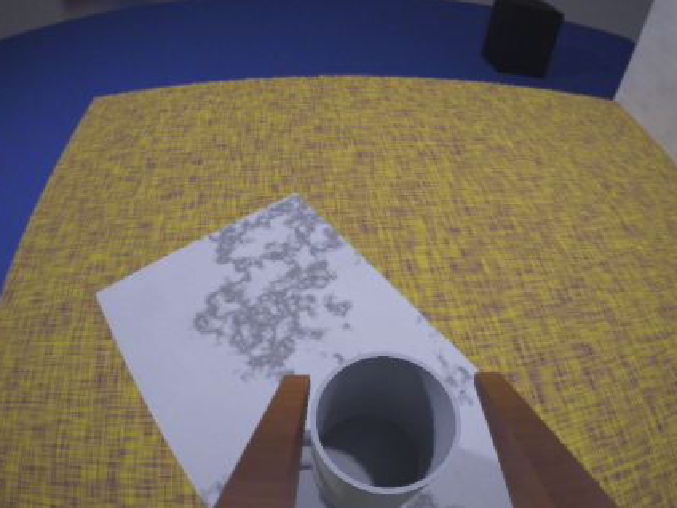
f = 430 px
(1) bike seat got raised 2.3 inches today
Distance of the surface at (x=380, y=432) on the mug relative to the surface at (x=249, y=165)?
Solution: about 13.4 inches
